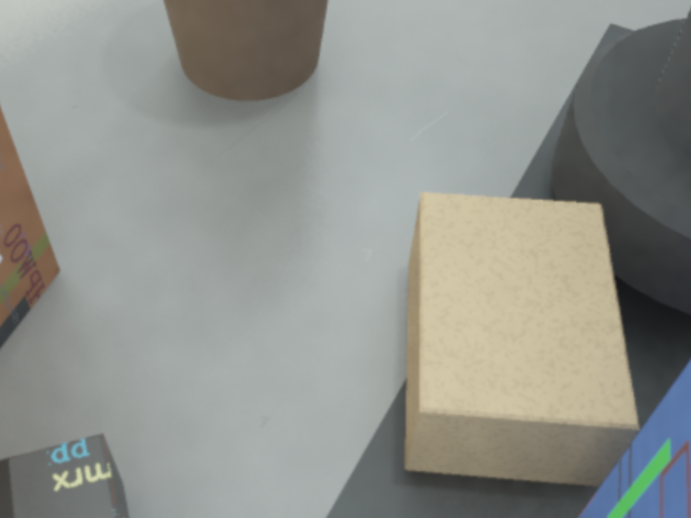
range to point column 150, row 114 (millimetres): 291
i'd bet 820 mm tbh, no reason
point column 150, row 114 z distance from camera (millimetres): 291
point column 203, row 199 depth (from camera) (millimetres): 268
